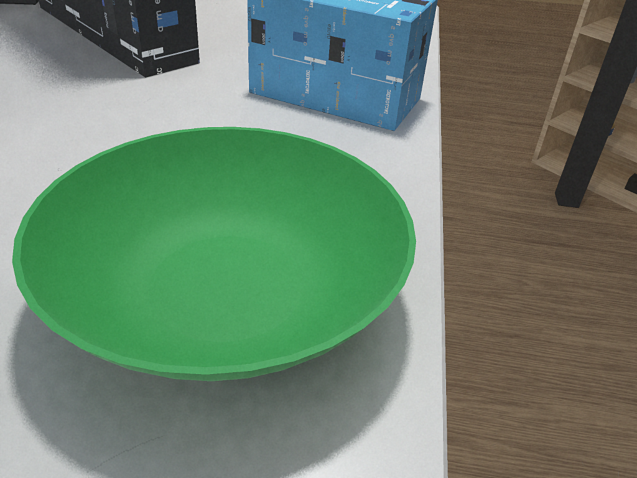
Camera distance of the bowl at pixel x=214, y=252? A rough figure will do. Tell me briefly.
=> I'd estimate 31 cm.
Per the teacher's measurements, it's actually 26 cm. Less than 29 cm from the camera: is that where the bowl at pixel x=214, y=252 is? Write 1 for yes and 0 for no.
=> 1
